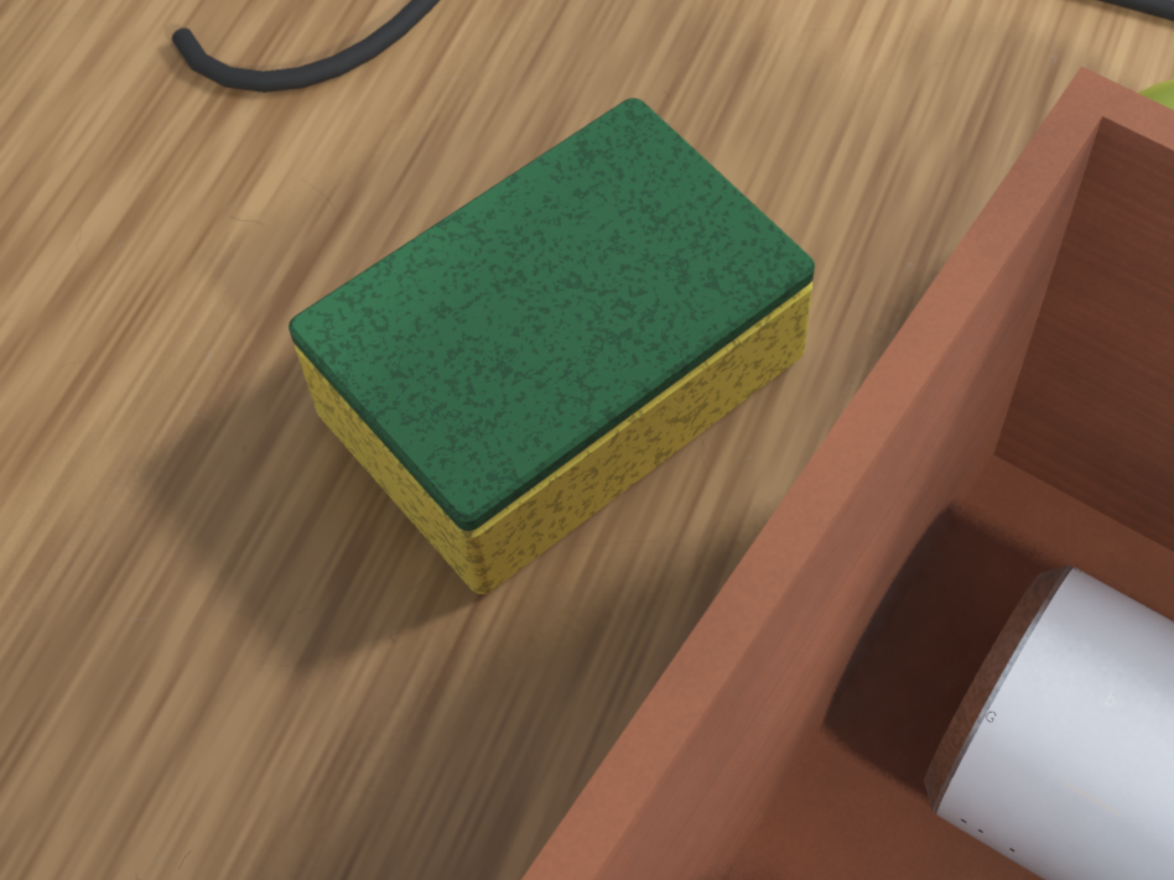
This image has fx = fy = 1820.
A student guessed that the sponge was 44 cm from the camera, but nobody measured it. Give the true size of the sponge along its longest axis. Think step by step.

Distance ≈ 38.7 cm
Edges: (368, 472), (739, 192)
Apparent size = √((739 − 368)² + (472 − 192)²) = 465 px
True size = distance × apparent size ÷ focal length = 38.7 × 465 ÷ 1820 = 9.9 cm
